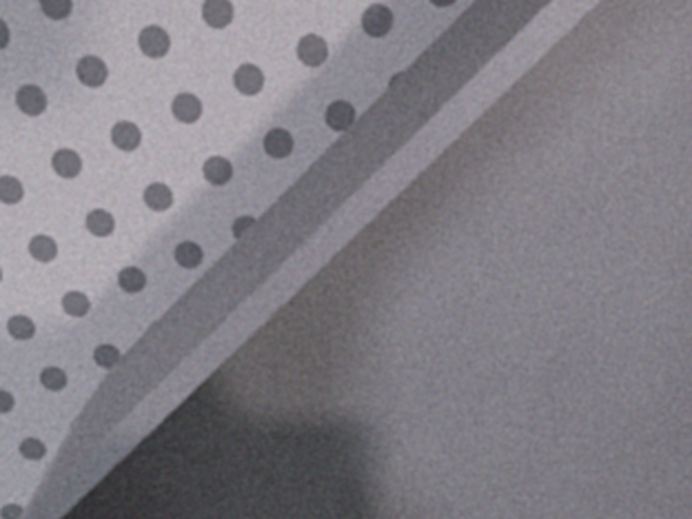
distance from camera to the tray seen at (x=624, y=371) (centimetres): 14.7
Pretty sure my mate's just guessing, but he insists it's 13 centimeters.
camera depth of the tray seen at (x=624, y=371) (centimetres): 14.7
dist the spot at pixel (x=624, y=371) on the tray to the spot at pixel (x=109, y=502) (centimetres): 9.9
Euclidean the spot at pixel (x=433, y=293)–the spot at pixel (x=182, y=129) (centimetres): 5.1
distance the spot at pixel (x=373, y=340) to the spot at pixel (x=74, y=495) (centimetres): 5.9
